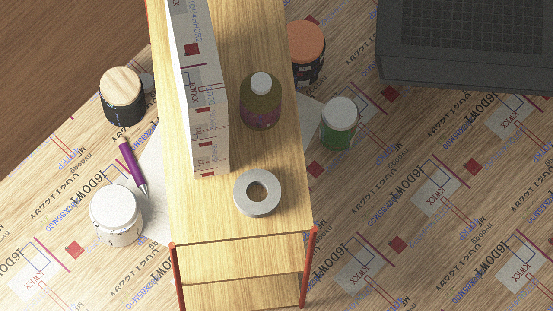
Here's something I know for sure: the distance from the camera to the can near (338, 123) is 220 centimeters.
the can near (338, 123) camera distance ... 220 centimeters
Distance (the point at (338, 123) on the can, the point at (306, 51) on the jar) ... 12 centimeters
